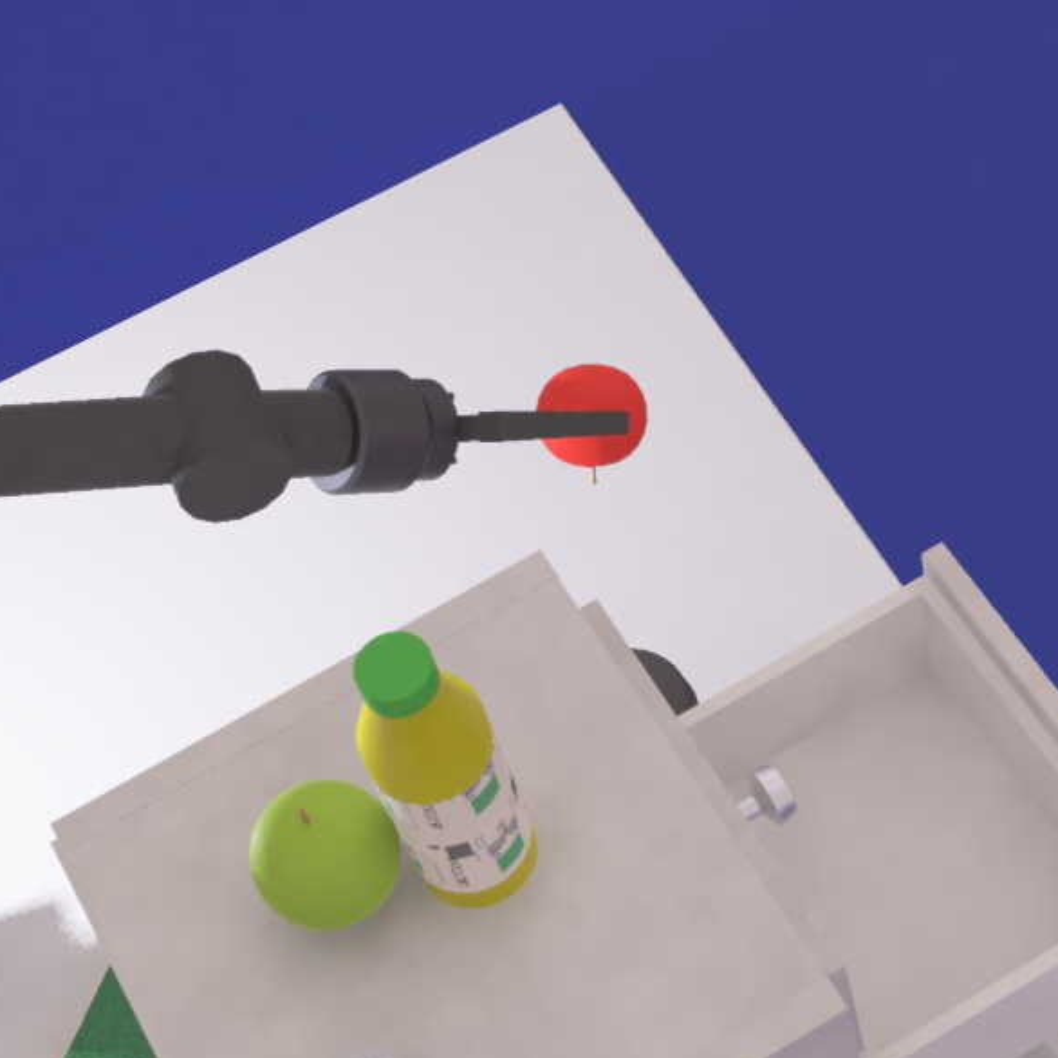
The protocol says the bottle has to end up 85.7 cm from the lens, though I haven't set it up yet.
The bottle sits 106.6 cm from the camera.
